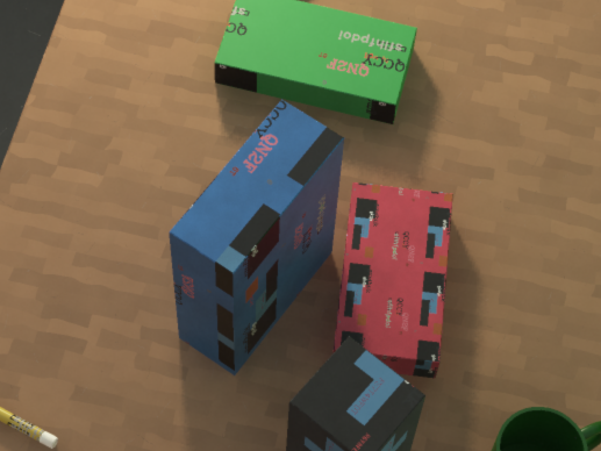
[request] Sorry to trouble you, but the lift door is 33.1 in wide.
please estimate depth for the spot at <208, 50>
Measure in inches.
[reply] 60.7
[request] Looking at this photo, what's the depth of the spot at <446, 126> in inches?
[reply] 59.4
